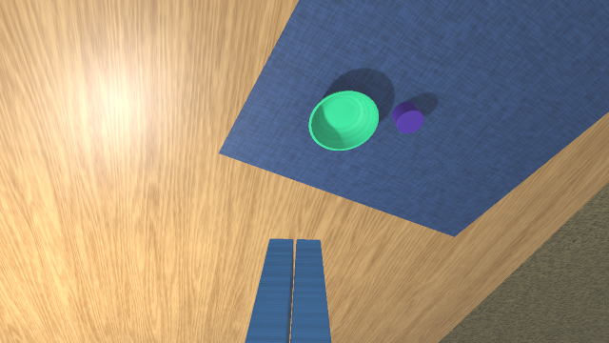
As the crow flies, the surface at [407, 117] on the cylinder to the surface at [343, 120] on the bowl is 0.077 m.
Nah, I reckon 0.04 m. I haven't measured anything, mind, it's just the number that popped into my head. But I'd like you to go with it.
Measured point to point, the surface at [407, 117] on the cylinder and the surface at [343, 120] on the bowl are 0.077 m apart.
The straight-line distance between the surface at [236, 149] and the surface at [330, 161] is 0.13 m.
